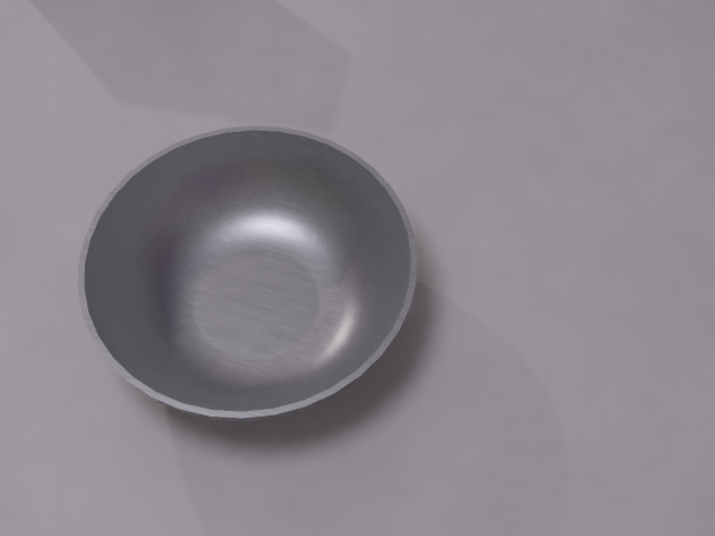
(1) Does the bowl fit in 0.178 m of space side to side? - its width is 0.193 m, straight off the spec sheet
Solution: No
